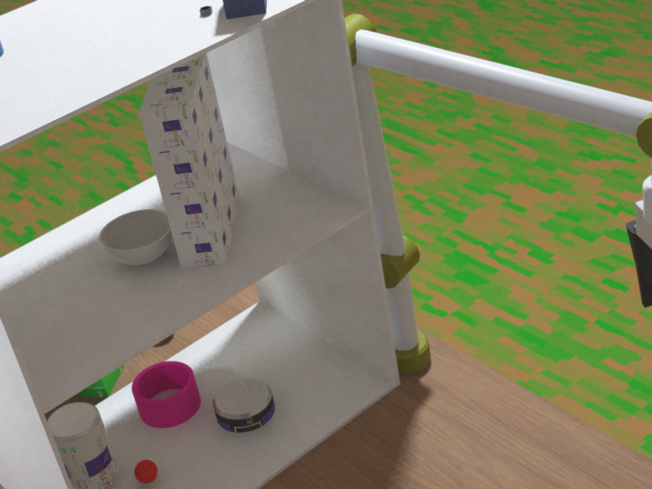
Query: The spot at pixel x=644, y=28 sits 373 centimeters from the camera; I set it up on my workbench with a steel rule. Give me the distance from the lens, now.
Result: 373 centimeters
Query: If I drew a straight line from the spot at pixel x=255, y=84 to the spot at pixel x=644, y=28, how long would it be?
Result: 275 centimeters
